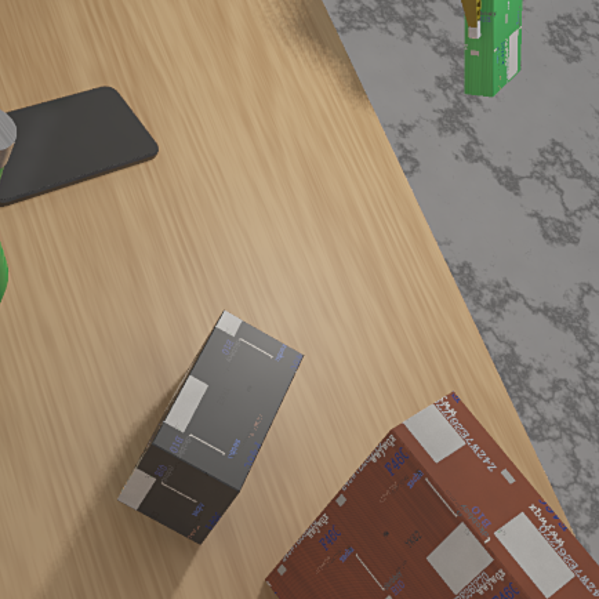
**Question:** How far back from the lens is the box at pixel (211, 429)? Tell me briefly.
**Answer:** Approximately 95.5 centimetres.

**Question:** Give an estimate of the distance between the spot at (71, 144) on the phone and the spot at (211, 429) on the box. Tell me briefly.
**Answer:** It comes to 30.2 centimetres.

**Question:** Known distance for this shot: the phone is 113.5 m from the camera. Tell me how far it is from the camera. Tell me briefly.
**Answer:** It looks closer to 113.5 centimetres, so I'd double-check that 113.5 m.

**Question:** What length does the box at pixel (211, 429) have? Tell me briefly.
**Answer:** That's around 14.6 centimetres.

